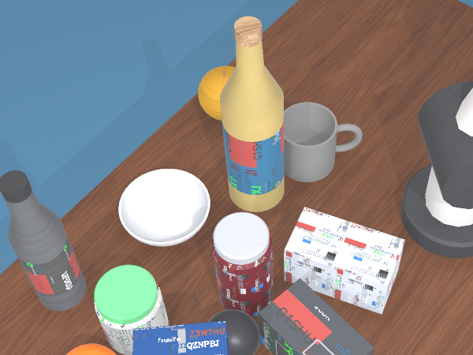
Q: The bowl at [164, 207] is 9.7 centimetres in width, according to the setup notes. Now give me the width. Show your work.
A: True span = 9.7 cm (from the question)
There's nothing to calculate: the width is 9.7 cm.
